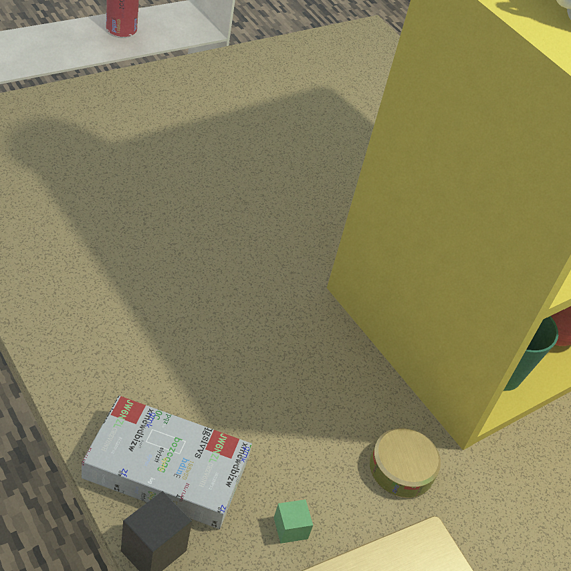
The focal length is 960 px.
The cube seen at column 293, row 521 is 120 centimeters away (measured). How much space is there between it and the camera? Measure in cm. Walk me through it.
Distance = 120.0 cm, as given
There's nothing to calculate: the depth is 120.0 cm.
